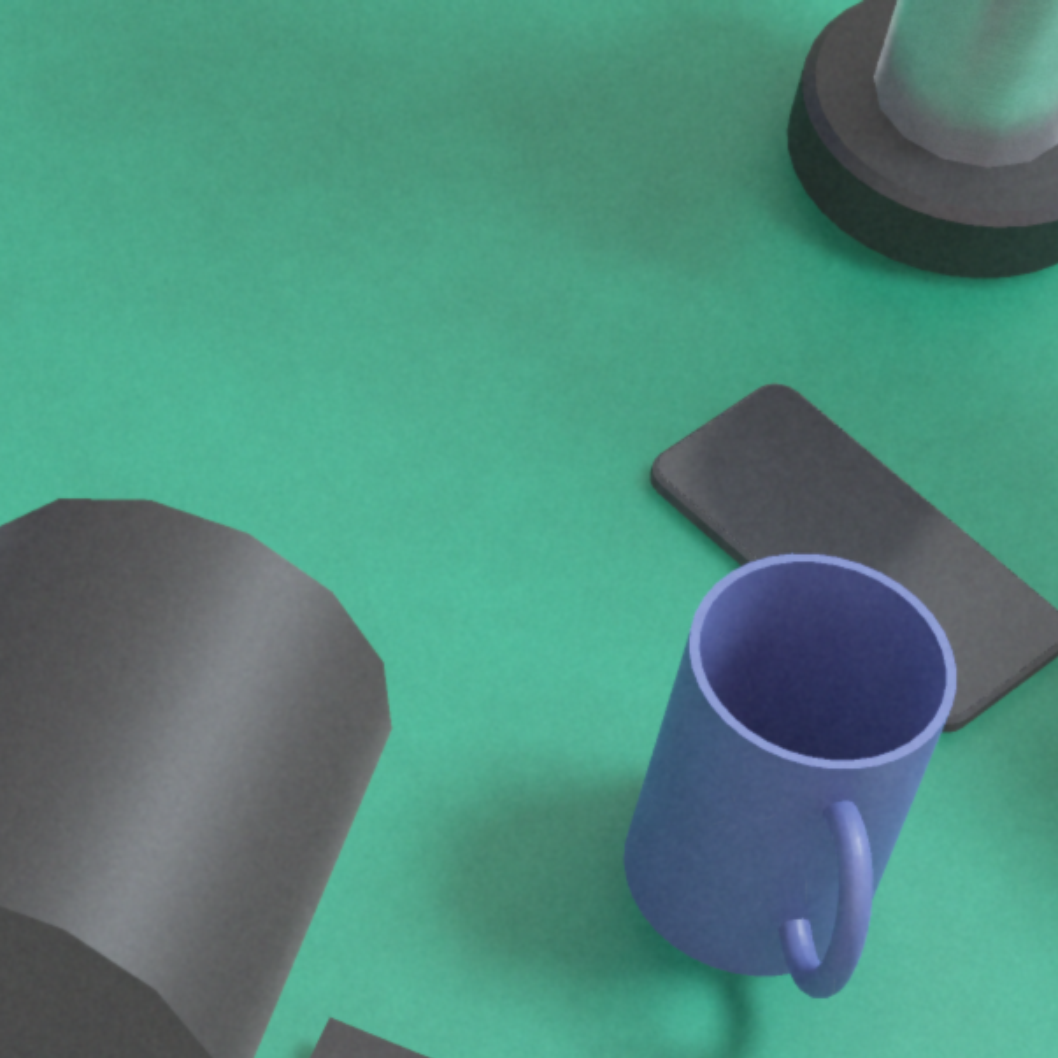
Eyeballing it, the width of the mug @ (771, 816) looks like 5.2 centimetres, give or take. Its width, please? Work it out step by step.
Distance from the camera ≈ 114.1 cm
Edges: (662, 724), (910, 807)
Size in pixels = √((910 − 662)² + (807 − 724)²) = 262 px
Focal length ≈ 3790 px
True size = distance from the camera × size in pixels ÷ focal length = 114.1 × 262 ÷ 3790 = 7.9 cm
